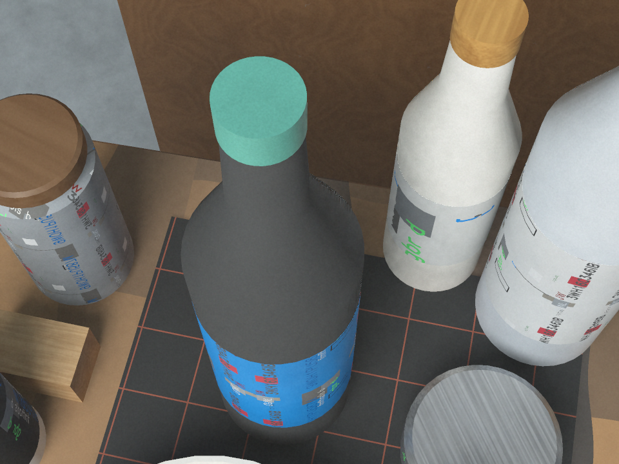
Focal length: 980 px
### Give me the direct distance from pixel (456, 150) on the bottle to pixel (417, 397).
Around 5.9 inches.

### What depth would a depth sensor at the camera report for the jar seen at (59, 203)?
Around 19.1 inches.

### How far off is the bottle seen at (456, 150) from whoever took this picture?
Around 18 inches.

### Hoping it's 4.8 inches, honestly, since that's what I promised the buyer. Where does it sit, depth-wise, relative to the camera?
Around 18 inches.

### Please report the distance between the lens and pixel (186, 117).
Around 48.6 inches.

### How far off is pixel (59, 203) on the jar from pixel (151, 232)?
Around 5.3 inches.

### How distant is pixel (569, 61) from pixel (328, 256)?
Around 27.2 inches.

